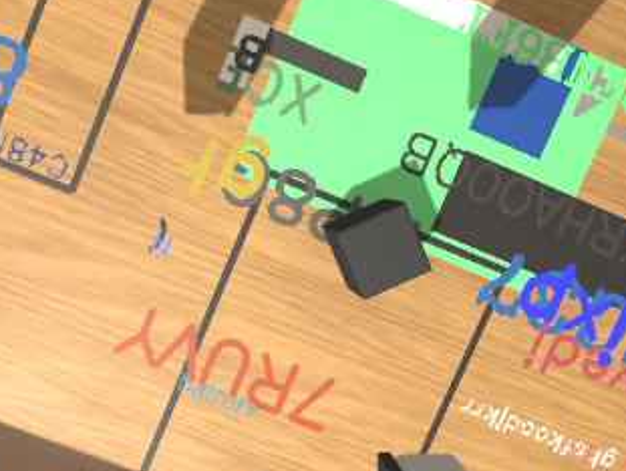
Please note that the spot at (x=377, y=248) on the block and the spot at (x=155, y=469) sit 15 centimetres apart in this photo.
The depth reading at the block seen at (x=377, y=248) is 32 centimetres.
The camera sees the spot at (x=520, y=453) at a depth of 38 centimetres.
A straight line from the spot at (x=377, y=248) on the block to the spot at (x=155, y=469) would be 15 centimetres long.
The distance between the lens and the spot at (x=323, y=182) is 35 centimetres.
